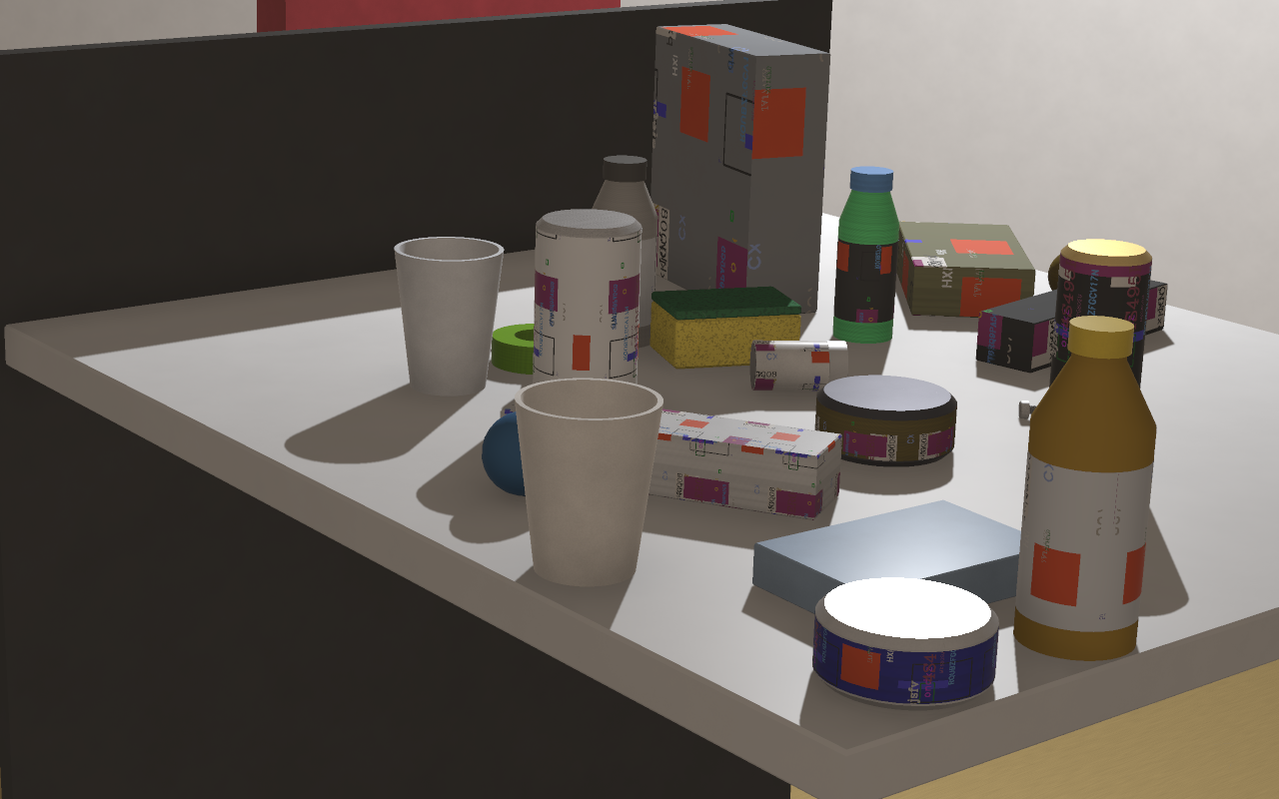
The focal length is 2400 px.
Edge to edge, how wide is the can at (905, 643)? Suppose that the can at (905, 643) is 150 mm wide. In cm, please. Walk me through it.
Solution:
Physical size ~ 15.0 cm (from the question)
So the width is 15.0 cm.
